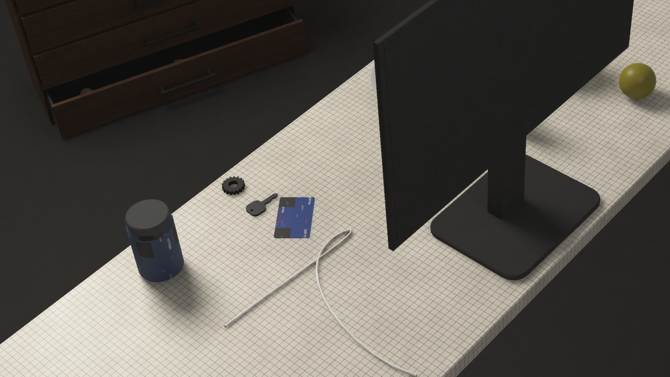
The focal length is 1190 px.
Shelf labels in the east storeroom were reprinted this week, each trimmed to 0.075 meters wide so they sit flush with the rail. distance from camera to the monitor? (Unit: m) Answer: 1.54
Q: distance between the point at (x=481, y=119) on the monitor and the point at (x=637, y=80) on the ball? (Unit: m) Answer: 0.45
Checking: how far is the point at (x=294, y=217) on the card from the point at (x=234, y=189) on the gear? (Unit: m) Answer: 0.11
